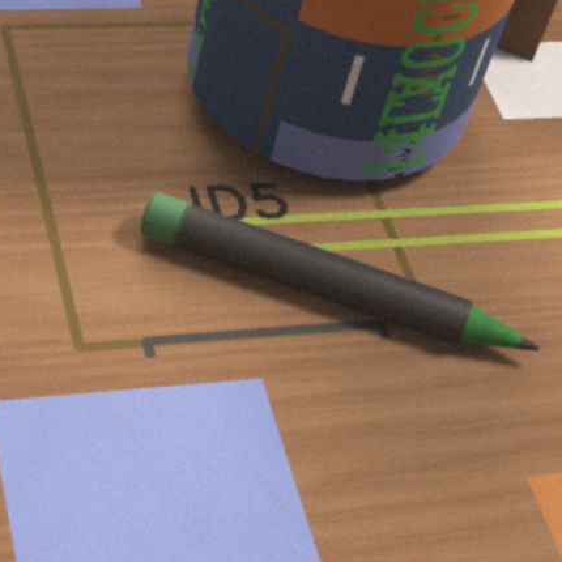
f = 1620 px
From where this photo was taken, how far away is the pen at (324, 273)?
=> 36 cm
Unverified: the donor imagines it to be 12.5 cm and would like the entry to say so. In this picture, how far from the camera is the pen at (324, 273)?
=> 36 cm
